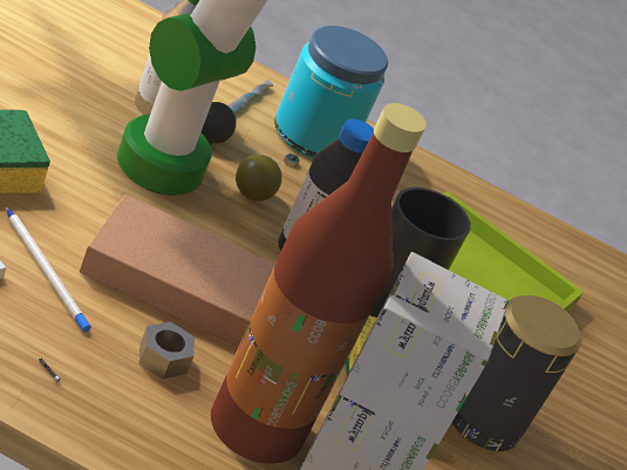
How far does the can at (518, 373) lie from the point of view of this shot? 44.2 in
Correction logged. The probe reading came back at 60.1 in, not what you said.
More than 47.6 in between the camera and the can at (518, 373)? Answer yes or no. Yes
